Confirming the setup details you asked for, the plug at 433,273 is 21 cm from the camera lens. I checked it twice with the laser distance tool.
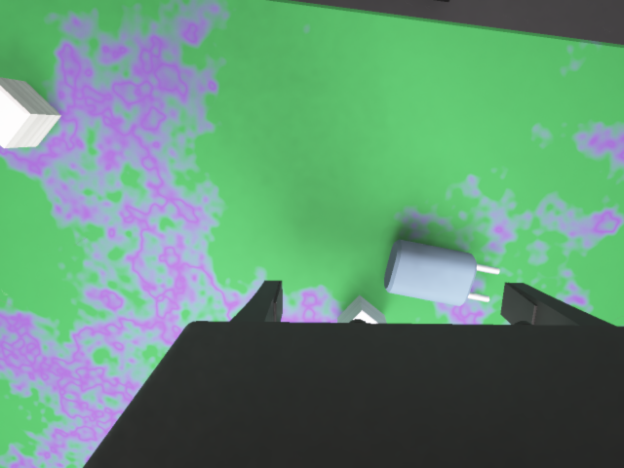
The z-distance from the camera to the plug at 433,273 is 21 cm.
